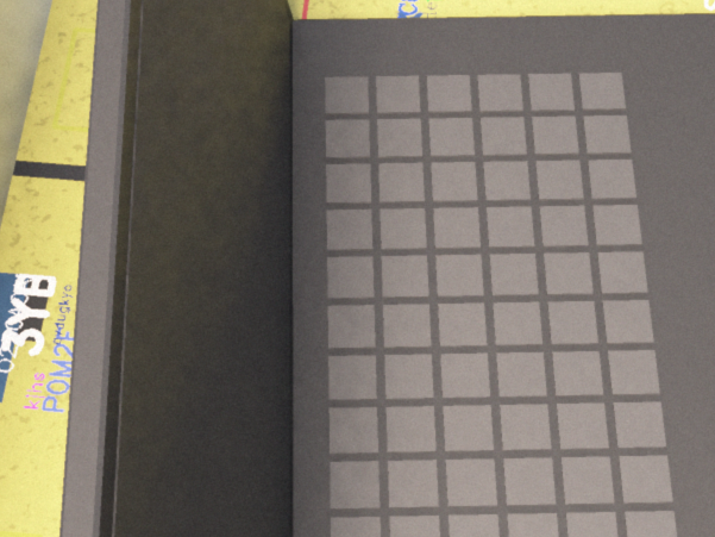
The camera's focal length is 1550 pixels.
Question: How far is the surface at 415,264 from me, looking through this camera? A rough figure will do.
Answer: It's roughly 21 inches from the lens.

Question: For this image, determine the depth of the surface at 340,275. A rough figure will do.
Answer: Maybe 21 inches.

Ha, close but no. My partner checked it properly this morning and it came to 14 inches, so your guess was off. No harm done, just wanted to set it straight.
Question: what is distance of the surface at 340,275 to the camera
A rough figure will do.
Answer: Depth: 14 inches.

